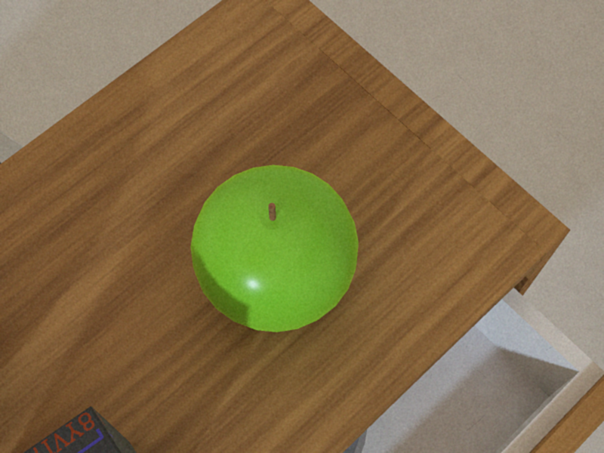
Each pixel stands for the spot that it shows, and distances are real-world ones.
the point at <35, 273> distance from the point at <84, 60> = 148.7 centimetres
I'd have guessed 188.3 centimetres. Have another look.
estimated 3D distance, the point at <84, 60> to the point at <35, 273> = 148.7 centimetres
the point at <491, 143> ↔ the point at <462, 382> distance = 132.3 centimetres
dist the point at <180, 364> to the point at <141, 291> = 3.6 centimetres
